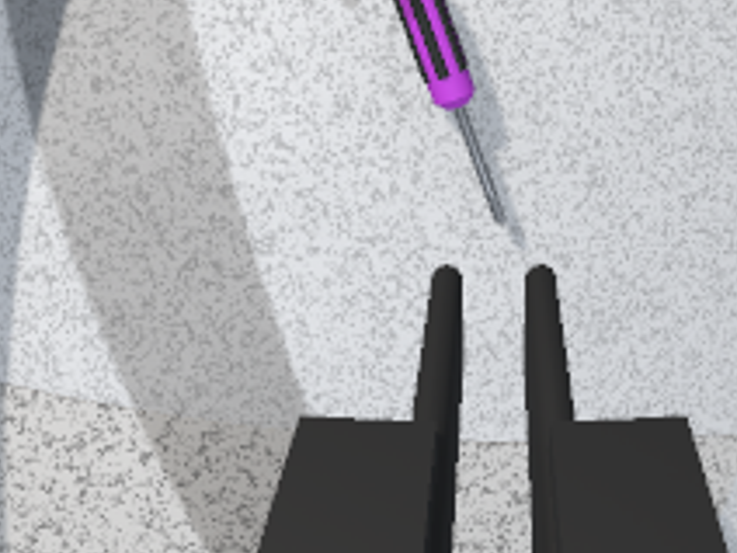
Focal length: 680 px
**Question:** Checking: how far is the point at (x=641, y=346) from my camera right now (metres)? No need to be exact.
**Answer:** Roughly 0.24 meters from the viewpoint.

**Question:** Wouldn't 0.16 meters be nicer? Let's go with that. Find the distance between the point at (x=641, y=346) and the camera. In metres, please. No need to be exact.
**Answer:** It's roughly 0.24 meters from the lens.

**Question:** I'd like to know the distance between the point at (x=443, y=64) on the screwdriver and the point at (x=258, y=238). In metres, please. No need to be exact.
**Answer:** ~0.08 meters

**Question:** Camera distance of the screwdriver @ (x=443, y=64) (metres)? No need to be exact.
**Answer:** Estimated at 0.18 meters.

